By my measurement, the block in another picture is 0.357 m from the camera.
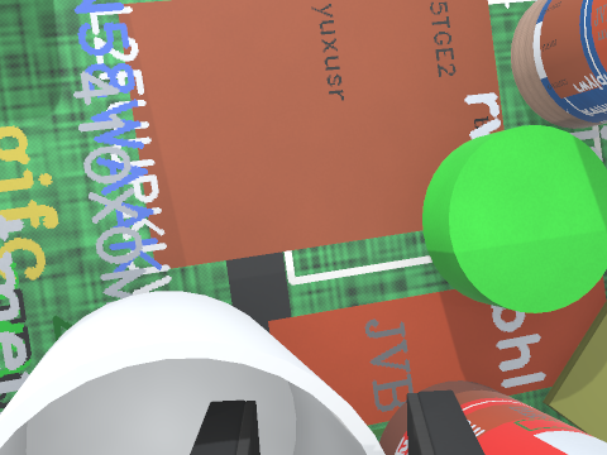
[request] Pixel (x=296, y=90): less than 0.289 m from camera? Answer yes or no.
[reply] yes
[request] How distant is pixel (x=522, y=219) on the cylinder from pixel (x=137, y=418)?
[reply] approx. 0.129 m
